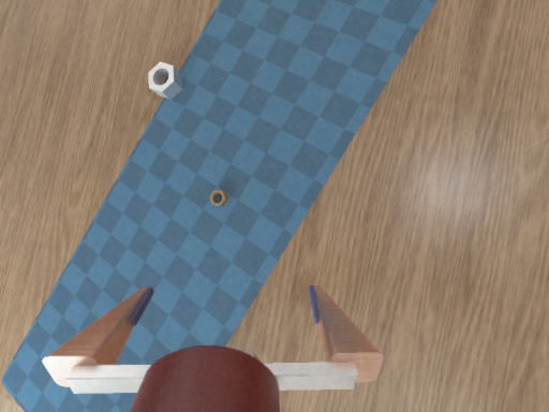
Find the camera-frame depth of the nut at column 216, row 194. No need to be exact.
11 inches
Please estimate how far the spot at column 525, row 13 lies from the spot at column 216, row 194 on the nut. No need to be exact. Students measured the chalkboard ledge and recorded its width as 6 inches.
13 inches
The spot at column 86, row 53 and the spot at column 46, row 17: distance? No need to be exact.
4 inches
